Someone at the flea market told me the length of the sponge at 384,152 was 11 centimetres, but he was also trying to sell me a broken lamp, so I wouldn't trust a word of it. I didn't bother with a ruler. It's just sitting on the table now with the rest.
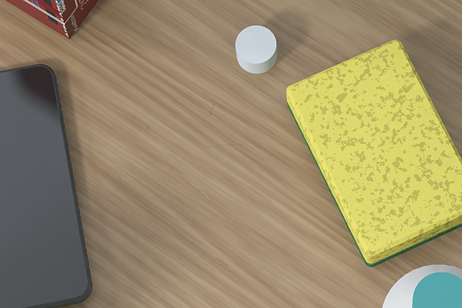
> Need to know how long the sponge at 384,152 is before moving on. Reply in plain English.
Looks like 12 centimetres.
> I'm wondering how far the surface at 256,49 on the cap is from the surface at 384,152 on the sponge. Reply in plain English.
Estimated: 10 centimetres.
